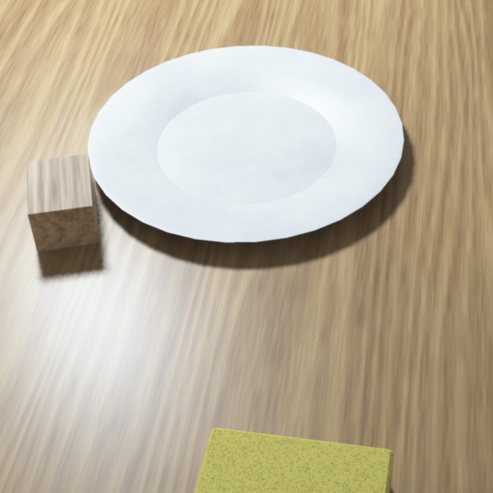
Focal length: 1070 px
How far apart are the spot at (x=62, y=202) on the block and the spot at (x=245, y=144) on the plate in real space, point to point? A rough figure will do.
17 cm.
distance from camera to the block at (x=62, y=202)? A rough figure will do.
76 cm.
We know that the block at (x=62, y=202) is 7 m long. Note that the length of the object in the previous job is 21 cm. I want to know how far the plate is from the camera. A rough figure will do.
86 cm.
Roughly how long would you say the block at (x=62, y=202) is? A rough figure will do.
7 m can't be right. It looks like about 7 cm.
